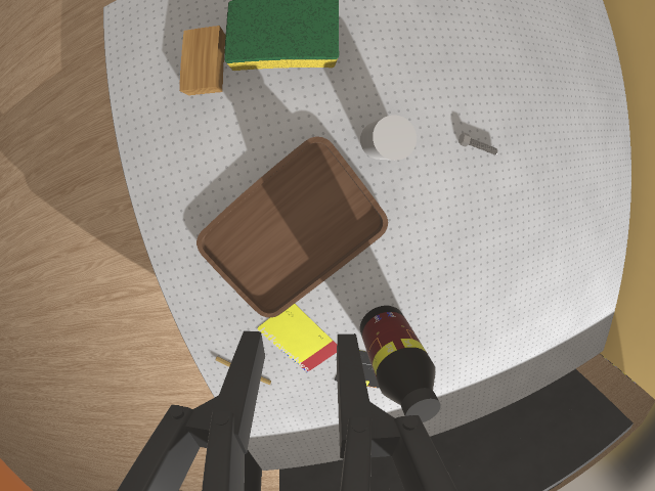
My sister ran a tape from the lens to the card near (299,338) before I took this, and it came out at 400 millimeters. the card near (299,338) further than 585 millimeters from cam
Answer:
no
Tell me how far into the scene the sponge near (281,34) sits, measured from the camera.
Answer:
It's 256 millimeters away.
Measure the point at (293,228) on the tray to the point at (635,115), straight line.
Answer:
Straight line: 673 millimeters.
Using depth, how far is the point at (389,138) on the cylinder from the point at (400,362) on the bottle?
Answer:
223 millimeters
